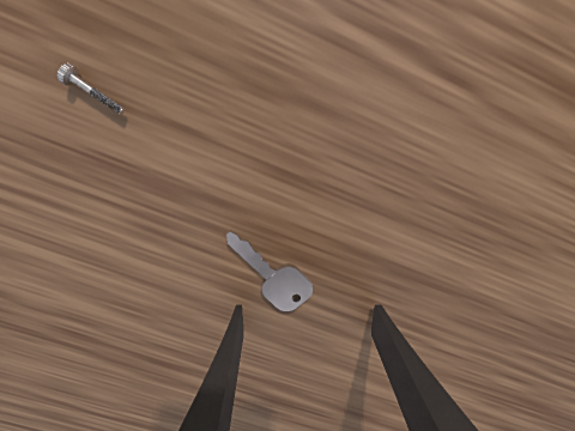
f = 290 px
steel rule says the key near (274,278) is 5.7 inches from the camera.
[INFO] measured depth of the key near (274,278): 5.7 inches.
